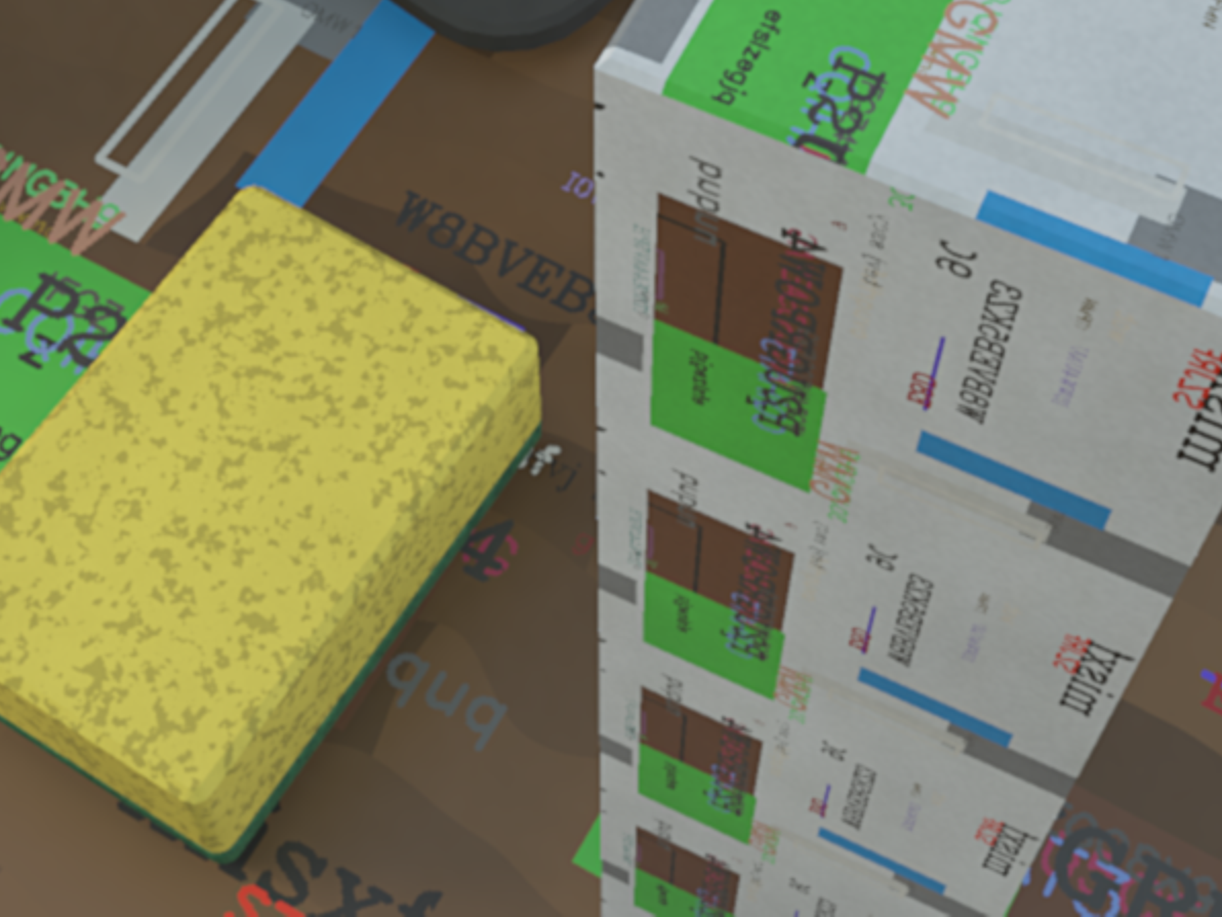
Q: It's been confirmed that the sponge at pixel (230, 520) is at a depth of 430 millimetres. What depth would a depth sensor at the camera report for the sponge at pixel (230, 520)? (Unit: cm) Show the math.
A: Depth = 43.0 cm (your figure)
Answer: 43.0 cm
